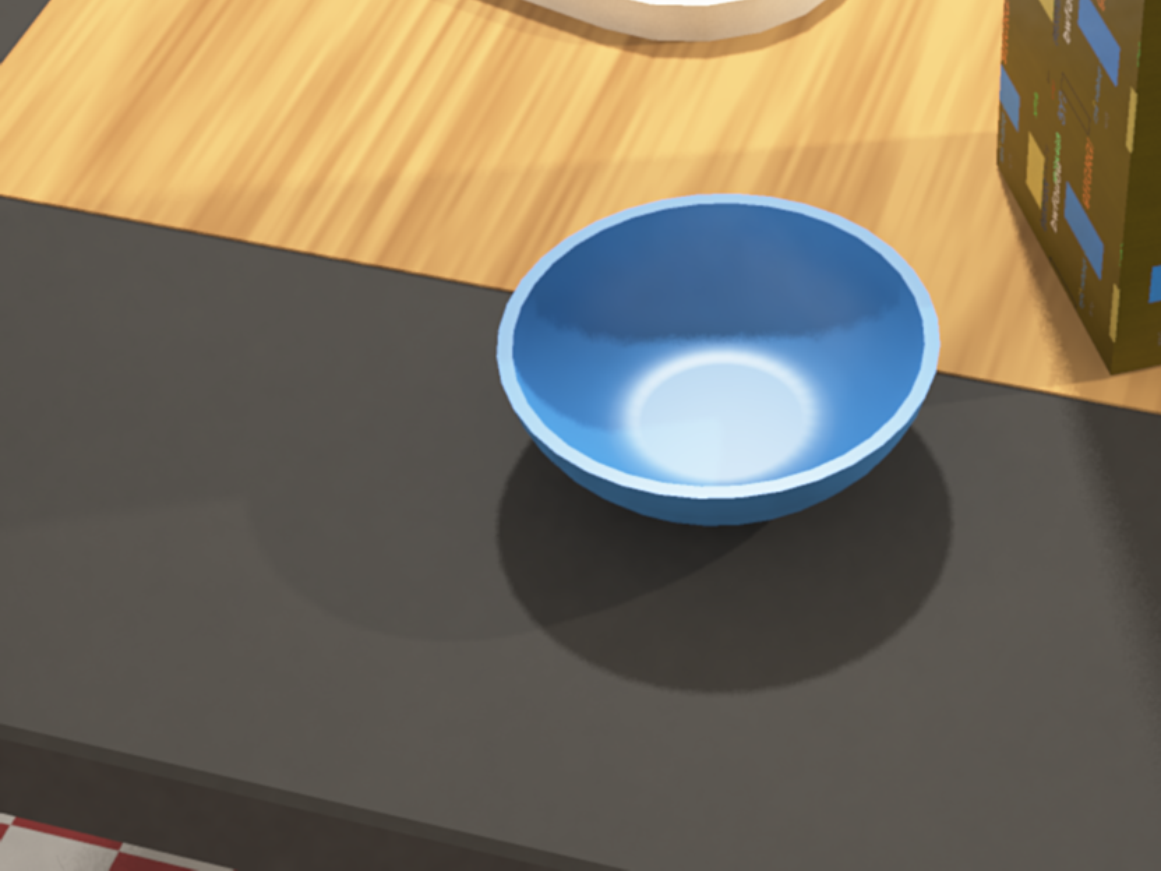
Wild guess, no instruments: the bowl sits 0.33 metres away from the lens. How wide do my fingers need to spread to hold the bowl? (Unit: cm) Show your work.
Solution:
Distance from the camera ≈ 58.7 cm
Edges: (498, 359), (937, 359)
Apparent size = 937 − 498 = 439 px
Focal length ≈ 2920 px
True size = distance from the camera × apparent size / focal length = 58.7 × 439 / 2920 = 8.8 cm
